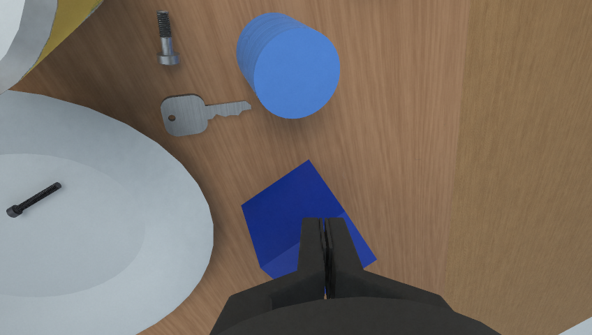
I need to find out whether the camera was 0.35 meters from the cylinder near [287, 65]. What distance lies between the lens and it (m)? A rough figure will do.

0.15 meters or so.

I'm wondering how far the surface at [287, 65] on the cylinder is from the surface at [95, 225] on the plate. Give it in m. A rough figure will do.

Estimated: 0.16 meters.

